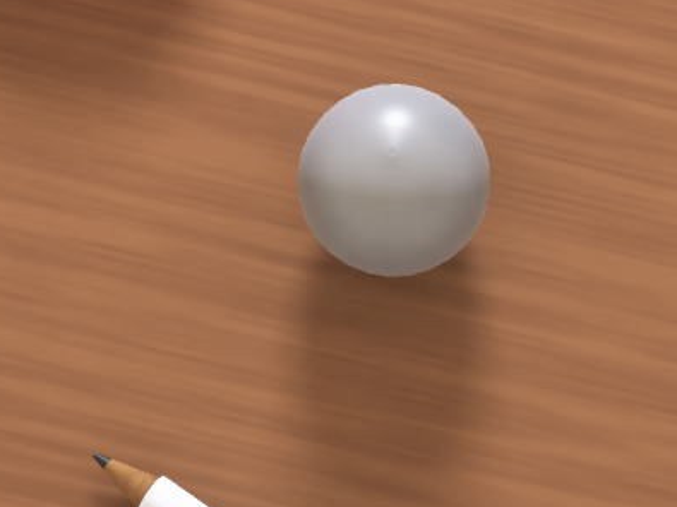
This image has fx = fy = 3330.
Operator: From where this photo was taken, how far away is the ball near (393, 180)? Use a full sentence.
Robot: The ball near (393, 180) sits 44 inches from the camera.
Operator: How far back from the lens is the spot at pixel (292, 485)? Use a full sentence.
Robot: The spot at pixel (292, 485) has a depth from the camera of 45.6 inches.
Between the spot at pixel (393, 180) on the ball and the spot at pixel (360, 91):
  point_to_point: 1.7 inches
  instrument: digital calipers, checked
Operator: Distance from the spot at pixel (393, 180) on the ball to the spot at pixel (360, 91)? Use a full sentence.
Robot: The segment joining the spot at pixel (393, 180) on the ball and the spot at pixel (360, 91) has a length of 1.7 inches.
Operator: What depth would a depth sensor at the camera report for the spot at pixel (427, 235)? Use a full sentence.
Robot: The distance between the lens and the spot at pixel (427, 235) is 45 inches.
